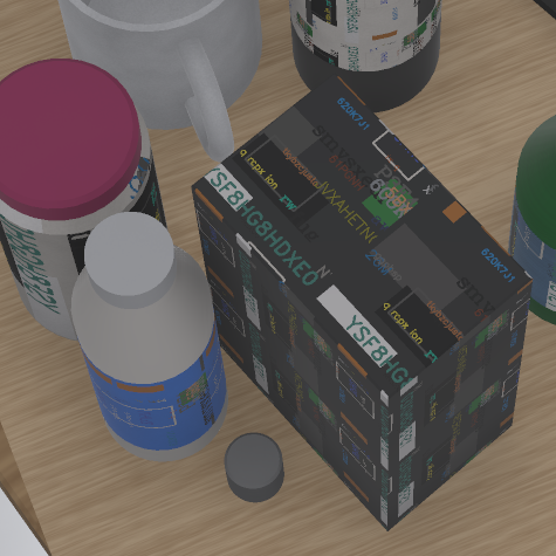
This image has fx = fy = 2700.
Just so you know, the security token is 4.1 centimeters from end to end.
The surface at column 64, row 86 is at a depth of 94 centimeters.
